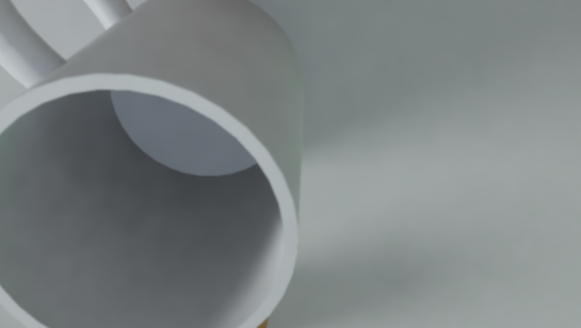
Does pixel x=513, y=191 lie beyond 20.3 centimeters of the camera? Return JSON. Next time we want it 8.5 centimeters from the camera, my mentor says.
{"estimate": true}
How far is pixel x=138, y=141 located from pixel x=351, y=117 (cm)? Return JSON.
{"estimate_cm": 7.7}
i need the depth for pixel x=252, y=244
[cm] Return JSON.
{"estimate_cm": 18}
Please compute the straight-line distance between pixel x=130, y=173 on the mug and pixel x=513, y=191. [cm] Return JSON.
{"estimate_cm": 14.1}
